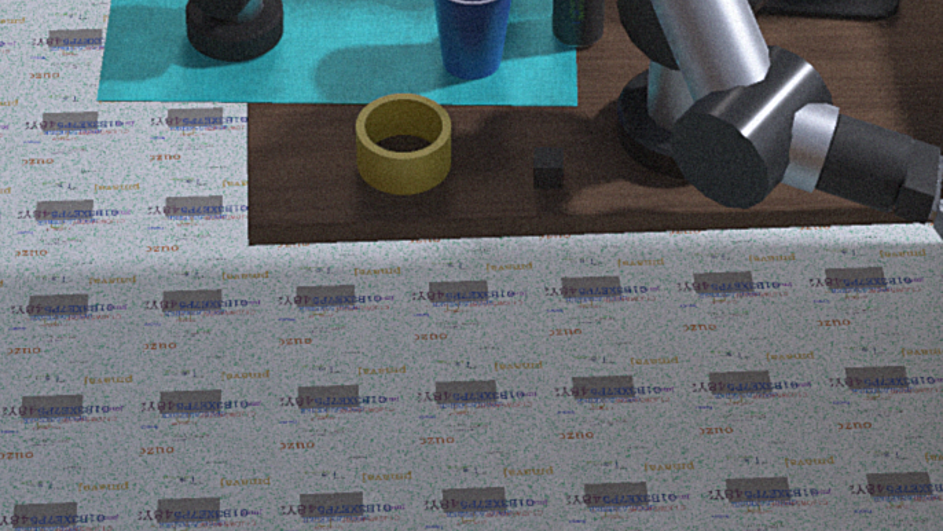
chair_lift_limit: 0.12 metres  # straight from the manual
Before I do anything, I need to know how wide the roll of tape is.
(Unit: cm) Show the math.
Distance from the camera ≈ 295.2 cm
Edge pixels: (356, 144), (450, 144)
Size in pixels = 450 − 356 = 94 px
Focal length ≈ 3070 px
Actual size = distance from the camera × size in pixels / focal length = 295.2 × 94 / 3070 = 9.0 cm
